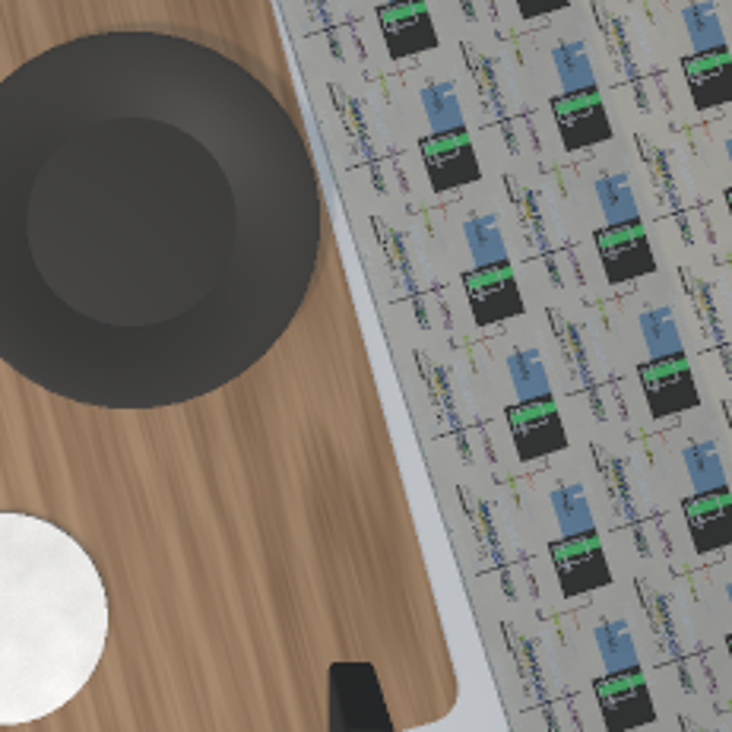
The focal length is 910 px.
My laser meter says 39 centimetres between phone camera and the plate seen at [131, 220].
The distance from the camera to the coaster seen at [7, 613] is 38.8 centimetres.
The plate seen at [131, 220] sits 39 centimetres from the camera.
